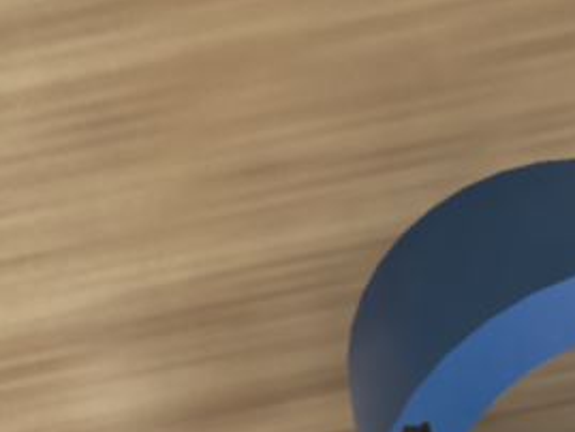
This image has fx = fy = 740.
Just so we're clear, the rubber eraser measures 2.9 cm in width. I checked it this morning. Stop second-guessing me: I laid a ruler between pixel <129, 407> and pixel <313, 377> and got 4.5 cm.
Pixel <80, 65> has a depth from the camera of 15.3 cm.
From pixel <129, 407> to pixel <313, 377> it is 4.5 cm.
